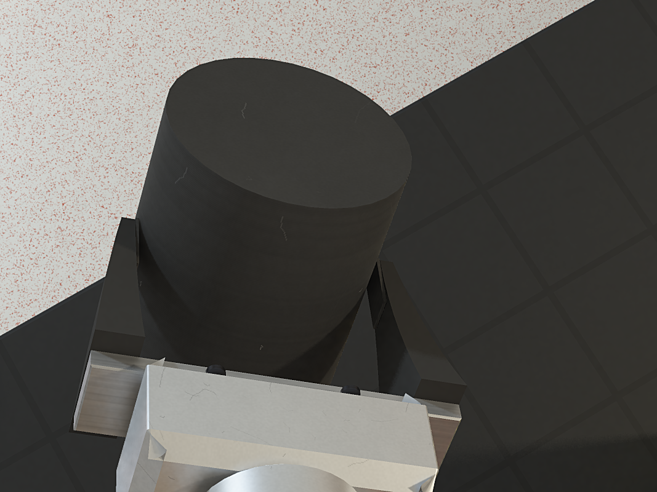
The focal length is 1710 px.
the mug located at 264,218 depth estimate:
434 millimeters
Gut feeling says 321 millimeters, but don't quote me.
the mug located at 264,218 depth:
434 millimeters
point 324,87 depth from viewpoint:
480 millimeters
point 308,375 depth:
476 millimeters
